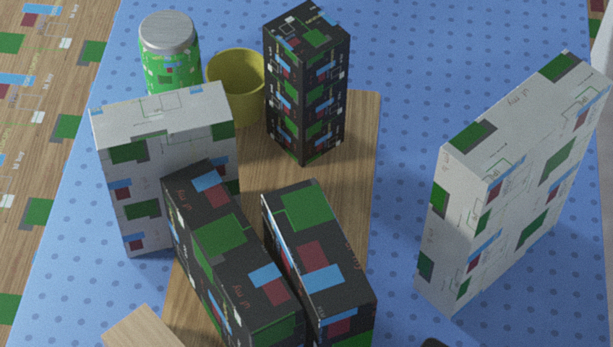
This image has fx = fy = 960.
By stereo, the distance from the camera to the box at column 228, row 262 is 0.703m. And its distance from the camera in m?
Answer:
0.703m
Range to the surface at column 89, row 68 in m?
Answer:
roughly 1.723m
